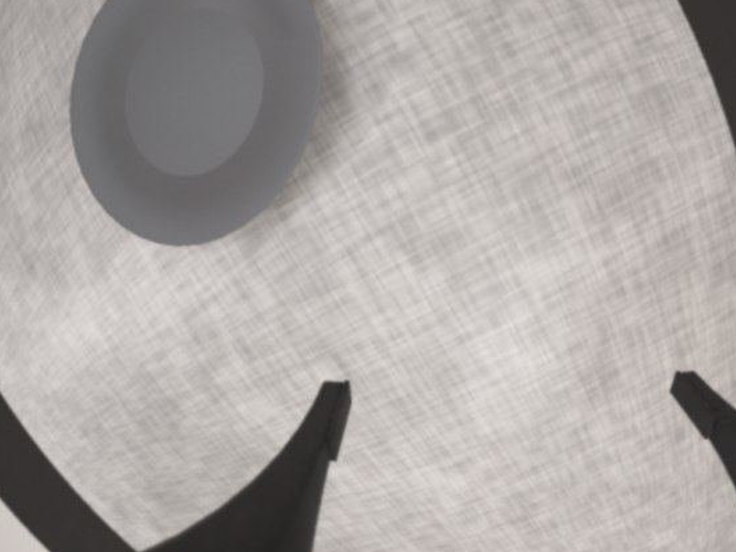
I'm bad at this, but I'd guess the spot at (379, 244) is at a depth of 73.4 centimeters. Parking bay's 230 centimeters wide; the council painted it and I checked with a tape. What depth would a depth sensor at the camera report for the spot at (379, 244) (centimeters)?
24.3 centimeters.

